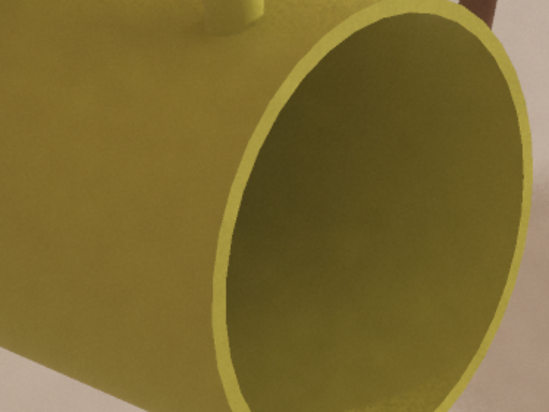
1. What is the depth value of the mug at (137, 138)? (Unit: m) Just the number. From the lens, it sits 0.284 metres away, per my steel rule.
0.284
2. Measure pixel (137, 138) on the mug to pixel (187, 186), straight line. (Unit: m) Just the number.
0.015
